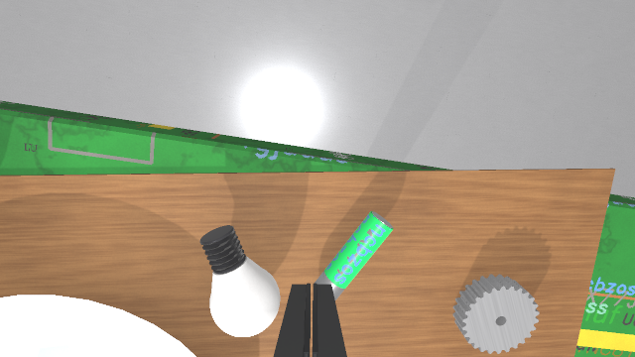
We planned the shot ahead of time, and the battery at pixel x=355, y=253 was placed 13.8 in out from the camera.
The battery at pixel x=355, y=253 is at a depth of 13.8 in.
